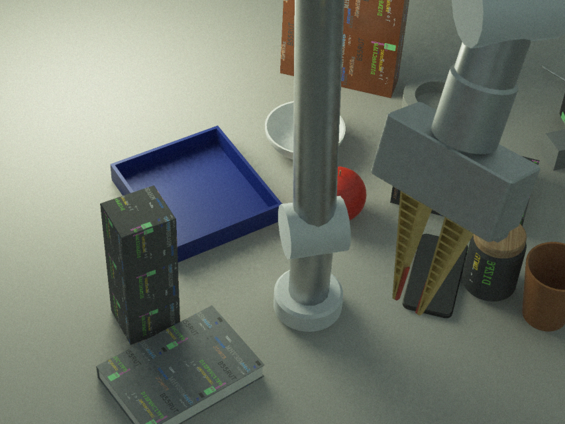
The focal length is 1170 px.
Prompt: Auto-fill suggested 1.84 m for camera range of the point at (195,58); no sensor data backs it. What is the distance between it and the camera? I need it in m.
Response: roughly 1.99 m

